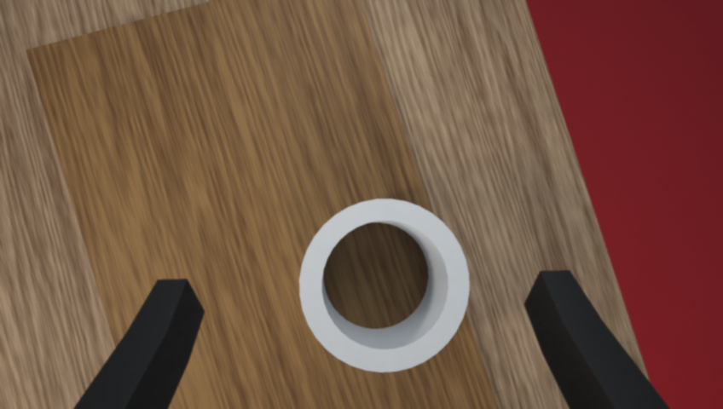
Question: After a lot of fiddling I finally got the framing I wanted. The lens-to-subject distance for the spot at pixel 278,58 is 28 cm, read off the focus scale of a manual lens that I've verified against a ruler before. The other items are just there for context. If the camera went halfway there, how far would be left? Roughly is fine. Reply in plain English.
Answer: It works out to 14 cm.

